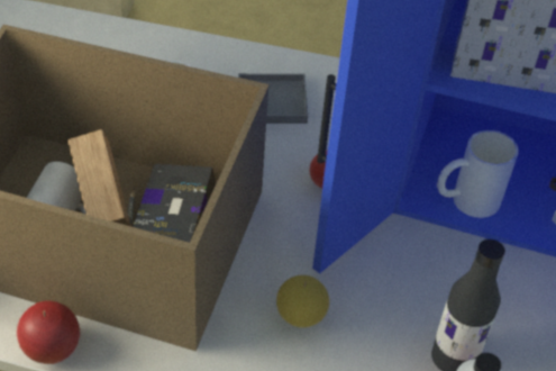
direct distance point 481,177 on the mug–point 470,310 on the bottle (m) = 0.27
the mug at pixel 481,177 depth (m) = 1.41
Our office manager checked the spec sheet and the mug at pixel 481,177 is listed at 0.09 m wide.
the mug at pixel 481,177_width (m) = 0.09
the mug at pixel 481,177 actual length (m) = 0.13
